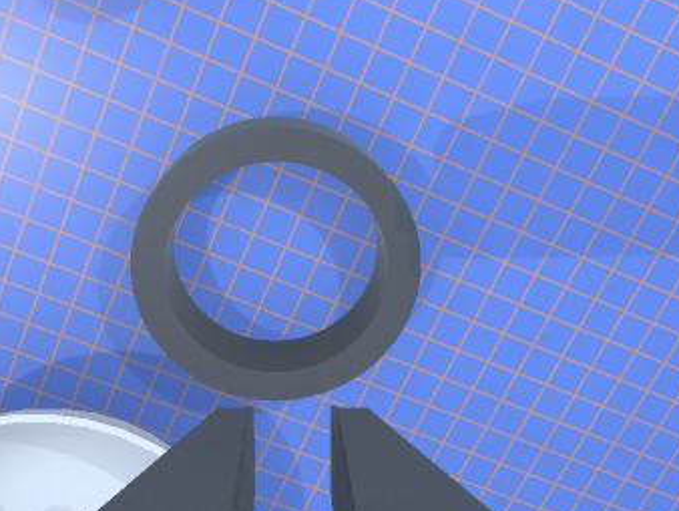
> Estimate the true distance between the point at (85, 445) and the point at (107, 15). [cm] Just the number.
16.6
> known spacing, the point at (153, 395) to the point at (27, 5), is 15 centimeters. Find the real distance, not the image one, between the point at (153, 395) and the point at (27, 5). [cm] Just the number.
15
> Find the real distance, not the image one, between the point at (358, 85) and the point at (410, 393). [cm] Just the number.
12.2
